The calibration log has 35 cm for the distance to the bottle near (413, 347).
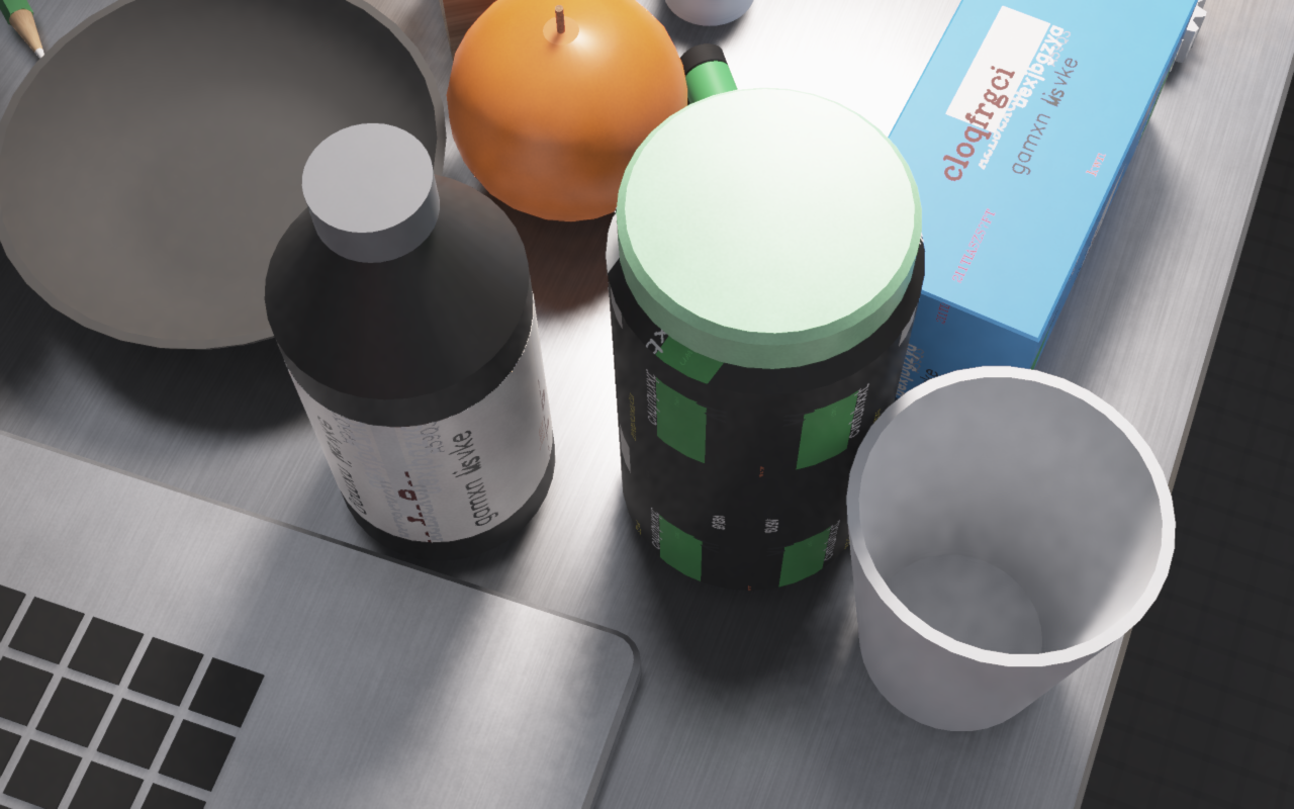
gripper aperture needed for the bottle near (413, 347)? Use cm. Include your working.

Distance = 35.0 cm (given)
Opposite edges: (296, 389), (532, 291)
Apparent span = sqrt((532 - 296)^2 + (389 - 291)^2) = 256 px
Focal length ≈ 1740 px
Real span = distance * apparent span / focal length = 35.0 * 256 / 1740 = 5.1 cm
